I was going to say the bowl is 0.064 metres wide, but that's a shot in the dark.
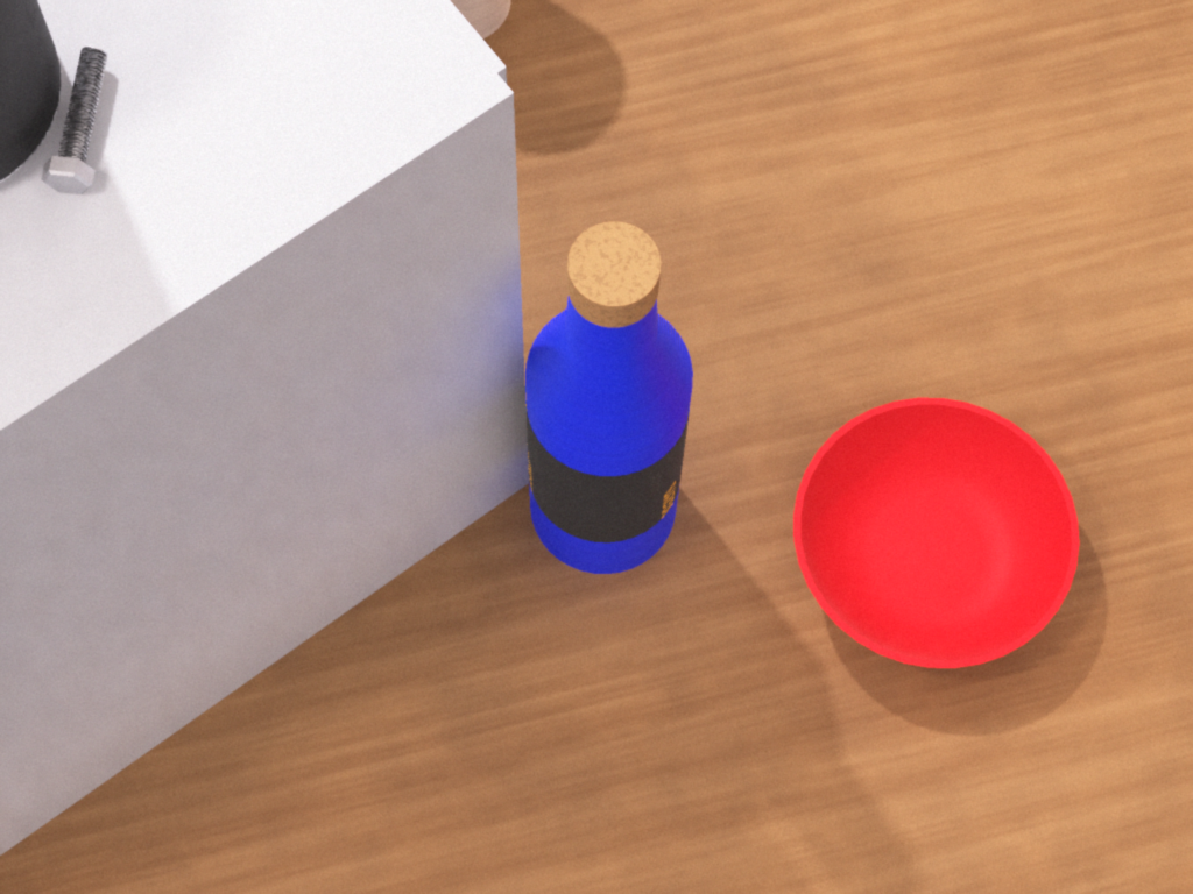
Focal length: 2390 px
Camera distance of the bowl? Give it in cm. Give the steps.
True size: about 11.3 cm
Endpoints: (793, 533), (1078, 533)
Size in pixels = 1078 - 793 = 285 px
Distance = focal length * true size / size in pixels = 2390 * 11.3 / 285 = 94.8 cm
